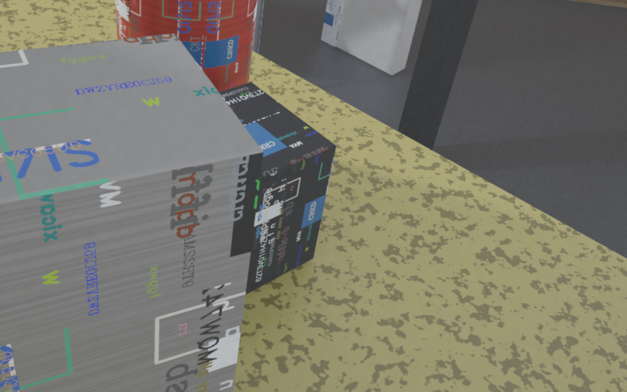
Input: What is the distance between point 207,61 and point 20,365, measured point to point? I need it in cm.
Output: Estimated: 23.3 cm.
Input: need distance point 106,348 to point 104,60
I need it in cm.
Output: I'd say 7.7 cm.
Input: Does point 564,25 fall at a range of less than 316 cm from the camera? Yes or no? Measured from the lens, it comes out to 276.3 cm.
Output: yes
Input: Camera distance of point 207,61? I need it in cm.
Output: The camera is 35.2 cm from point 207,61.
